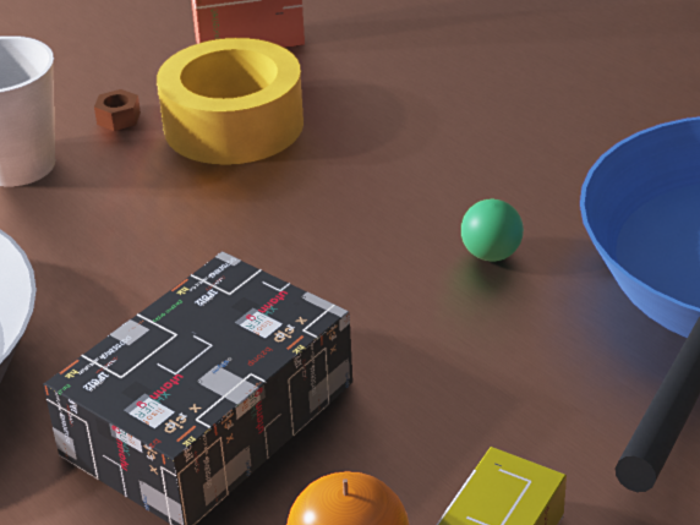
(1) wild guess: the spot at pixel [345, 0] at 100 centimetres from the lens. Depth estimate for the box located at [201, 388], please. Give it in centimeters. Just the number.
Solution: 82.3
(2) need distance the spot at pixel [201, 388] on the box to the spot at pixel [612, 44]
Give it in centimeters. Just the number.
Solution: 57.6
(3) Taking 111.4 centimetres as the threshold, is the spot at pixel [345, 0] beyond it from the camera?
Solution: yes
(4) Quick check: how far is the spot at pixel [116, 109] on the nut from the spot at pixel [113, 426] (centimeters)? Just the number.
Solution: 40.7
